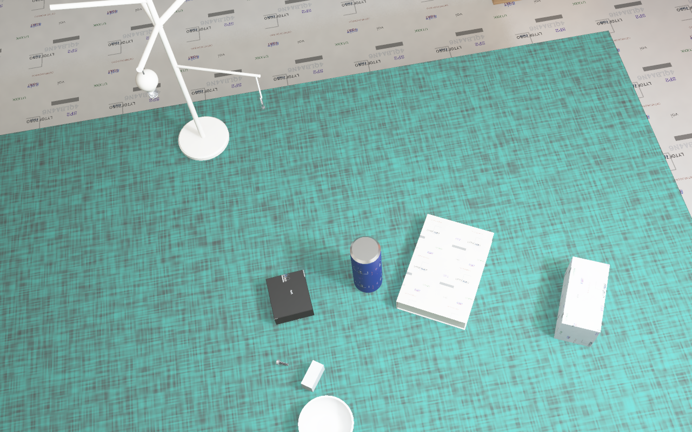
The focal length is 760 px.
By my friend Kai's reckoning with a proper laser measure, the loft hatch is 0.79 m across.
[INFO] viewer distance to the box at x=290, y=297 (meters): 1.37
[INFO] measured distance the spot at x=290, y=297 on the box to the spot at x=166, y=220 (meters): 0.31
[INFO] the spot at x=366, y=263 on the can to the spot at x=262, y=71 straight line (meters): 1.36
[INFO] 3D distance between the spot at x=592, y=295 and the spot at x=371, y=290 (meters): 0.38
